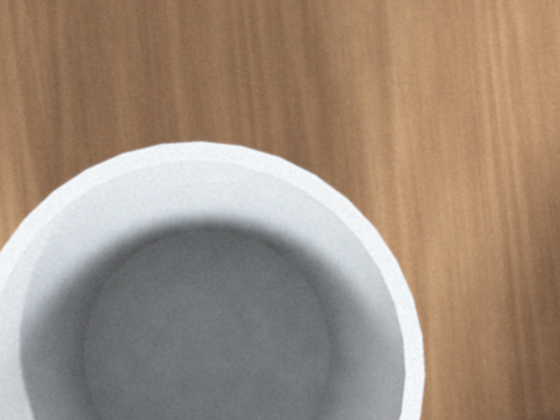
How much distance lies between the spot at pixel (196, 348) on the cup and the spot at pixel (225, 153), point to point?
0.094 meters

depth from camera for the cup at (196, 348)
0.649 meters

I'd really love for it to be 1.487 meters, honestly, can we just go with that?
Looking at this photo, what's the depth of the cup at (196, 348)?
0.649 meters

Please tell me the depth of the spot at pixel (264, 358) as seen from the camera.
0.649 meters

